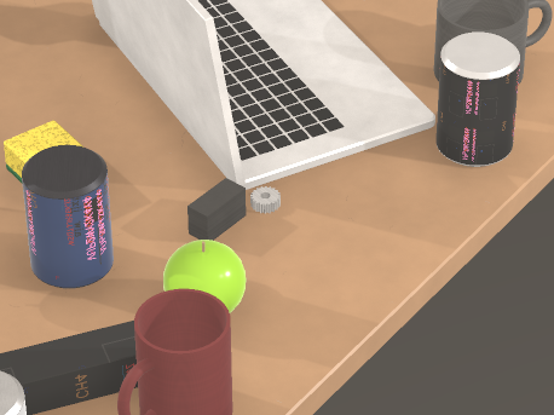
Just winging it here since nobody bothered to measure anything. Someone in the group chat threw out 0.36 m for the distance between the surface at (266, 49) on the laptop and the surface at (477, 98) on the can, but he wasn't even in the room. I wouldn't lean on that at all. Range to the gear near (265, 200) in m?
Roughly 1.93 m
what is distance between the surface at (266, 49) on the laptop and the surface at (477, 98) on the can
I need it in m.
Roughly 0.28 m
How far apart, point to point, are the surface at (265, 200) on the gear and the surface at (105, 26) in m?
Roughly 0.33 m
